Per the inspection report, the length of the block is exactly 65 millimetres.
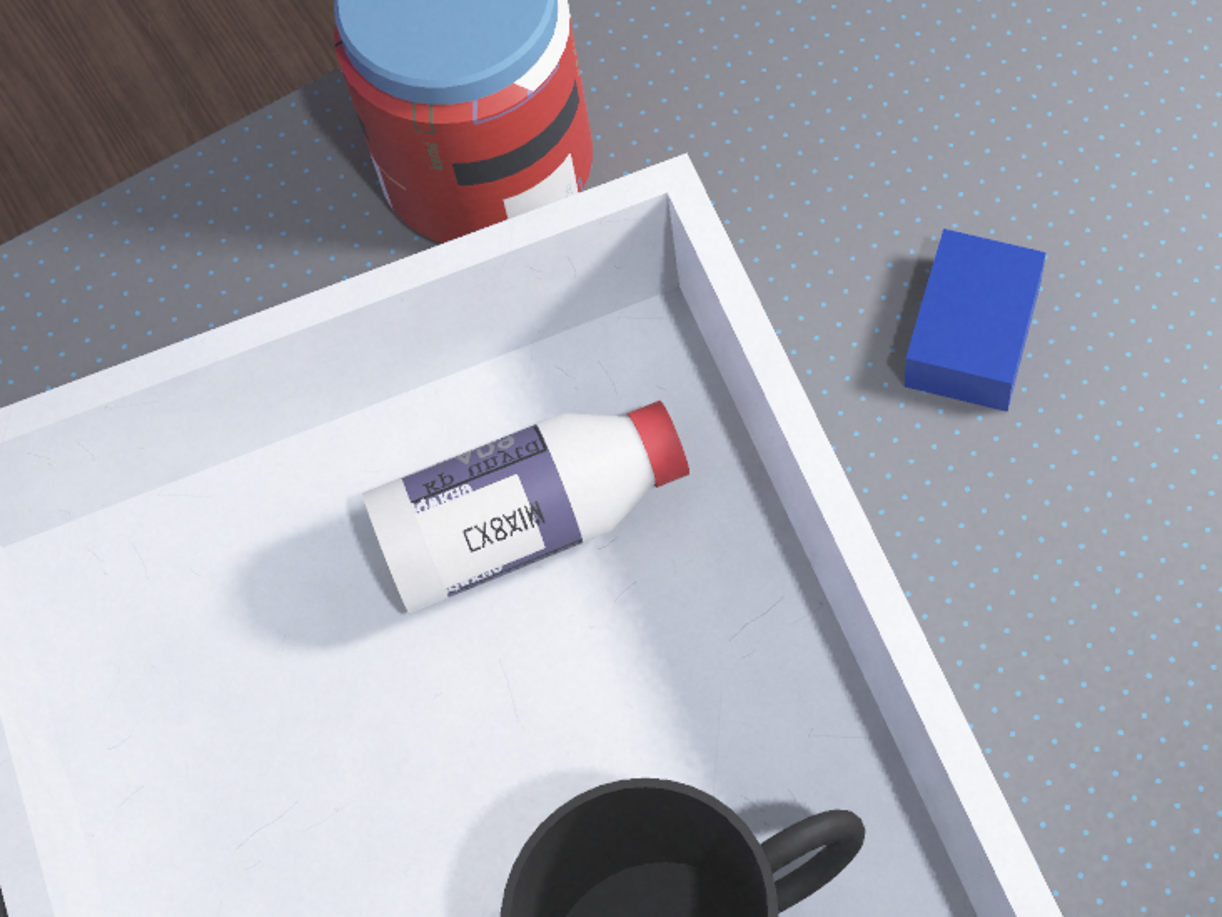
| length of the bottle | 113 millimetres. |
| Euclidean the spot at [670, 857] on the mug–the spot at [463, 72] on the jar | 288 millimetres. |
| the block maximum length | 65 millimetres. |
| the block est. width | 42 millimetres. |
